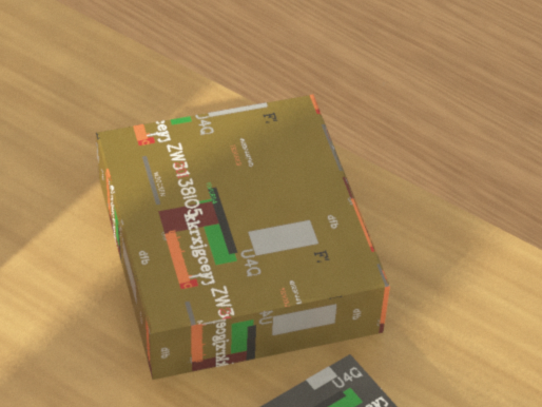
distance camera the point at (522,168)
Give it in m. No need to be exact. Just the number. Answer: 1.4
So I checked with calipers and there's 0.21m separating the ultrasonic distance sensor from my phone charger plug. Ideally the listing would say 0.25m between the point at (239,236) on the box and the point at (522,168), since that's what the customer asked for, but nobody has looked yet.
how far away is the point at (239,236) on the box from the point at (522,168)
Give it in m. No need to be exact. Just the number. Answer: 0.92
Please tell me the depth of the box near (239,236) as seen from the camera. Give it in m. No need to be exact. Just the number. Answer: 0.52
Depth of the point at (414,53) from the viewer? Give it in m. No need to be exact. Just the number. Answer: 1.5
